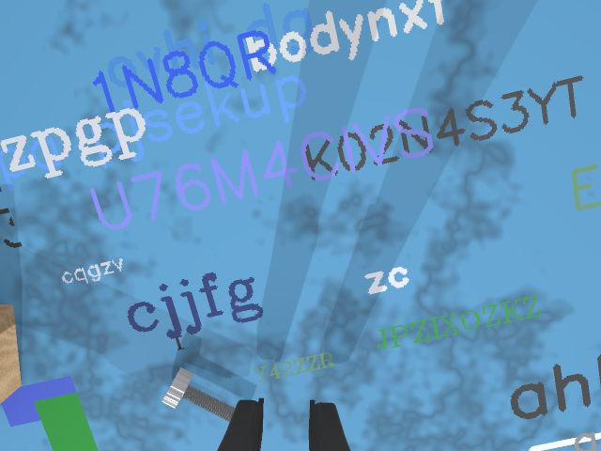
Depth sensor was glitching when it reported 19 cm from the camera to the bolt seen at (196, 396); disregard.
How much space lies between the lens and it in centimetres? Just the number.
14.5
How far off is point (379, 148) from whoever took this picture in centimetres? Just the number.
13.6
